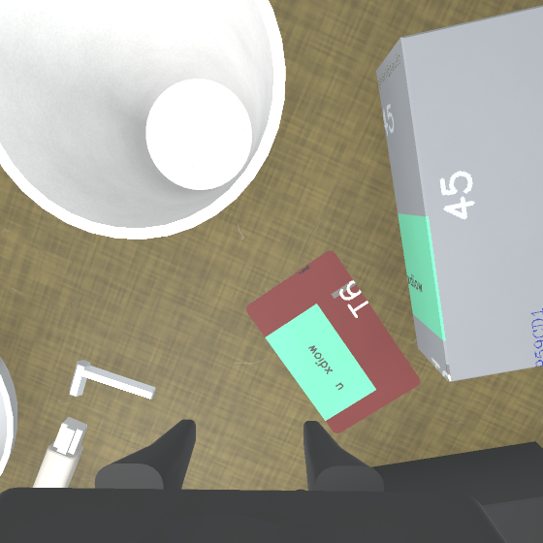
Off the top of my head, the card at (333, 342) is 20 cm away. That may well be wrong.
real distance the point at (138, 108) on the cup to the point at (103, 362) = 13 cm.
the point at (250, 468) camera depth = 22.8 cm.
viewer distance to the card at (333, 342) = 21.3 cm.
